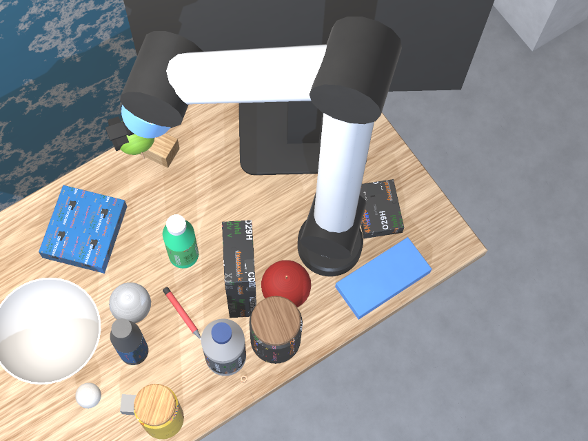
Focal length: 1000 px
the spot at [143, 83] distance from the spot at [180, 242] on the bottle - 1.3 feet.
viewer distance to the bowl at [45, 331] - 5.3 feet.
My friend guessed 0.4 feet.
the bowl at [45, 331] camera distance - 5.3 feet.
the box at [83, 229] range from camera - 5.4 feet.
